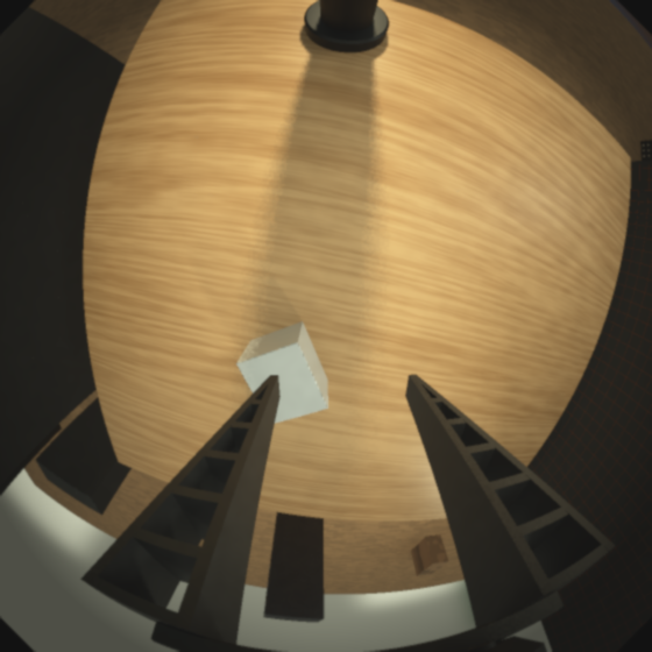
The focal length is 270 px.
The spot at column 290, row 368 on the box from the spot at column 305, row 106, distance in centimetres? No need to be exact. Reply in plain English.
Roughly 25 cm.
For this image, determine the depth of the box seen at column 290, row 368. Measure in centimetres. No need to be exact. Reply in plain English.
It's about 23 cm away.
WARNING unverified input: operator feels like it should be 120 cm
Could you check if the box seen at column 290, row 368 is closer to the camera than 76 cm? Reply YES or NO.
YES
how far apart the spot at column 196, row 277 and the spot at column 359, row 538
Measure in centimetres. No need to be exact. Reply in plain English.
Approximately 265 cm.
